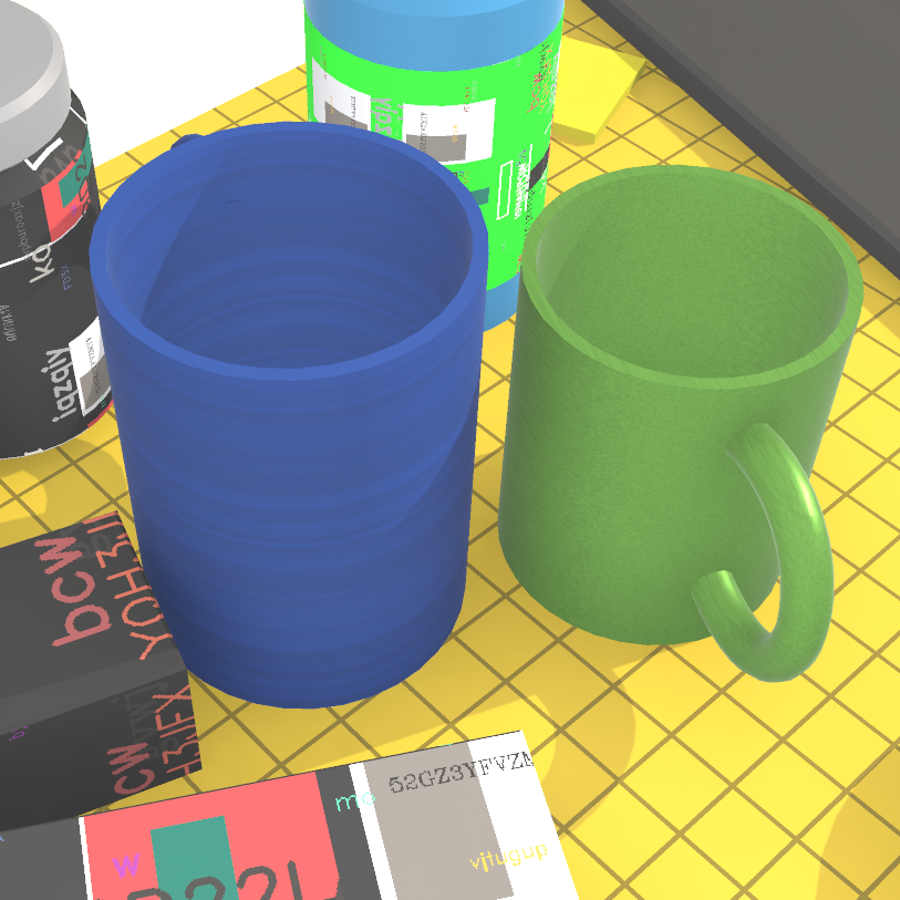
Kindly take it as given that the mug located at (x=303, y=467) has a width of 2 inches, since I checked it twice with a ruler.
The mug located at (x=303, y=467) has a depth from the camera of 8.2 inches.
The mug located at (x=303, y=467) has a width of 2 inches.
